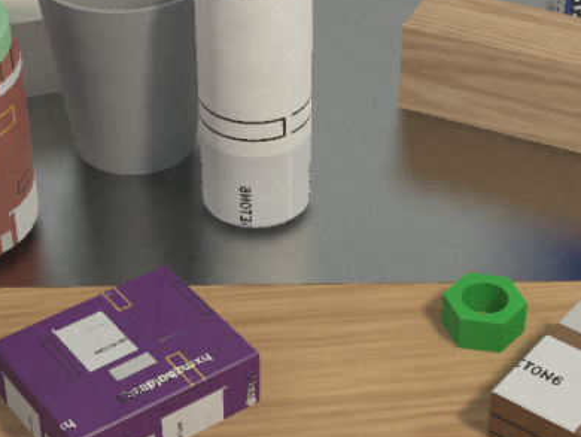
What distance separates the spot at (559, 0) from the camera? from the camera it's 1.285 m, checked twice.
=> You said it's 1.285 m.
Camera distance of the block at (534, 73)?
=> The camera is 1.135 m from the block at (534, 73).
